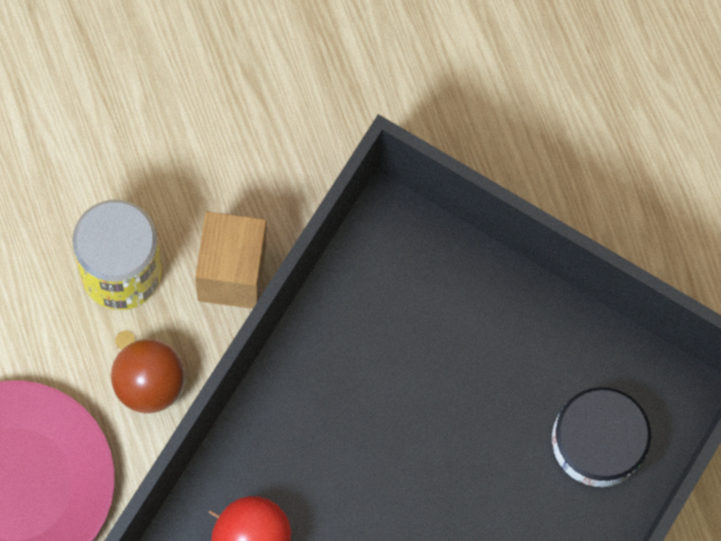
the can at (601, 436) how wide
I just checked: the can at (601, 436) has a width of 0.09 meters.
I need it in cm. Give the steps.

True span = 9.0 cm, as given
So the width is 9.0 cm.
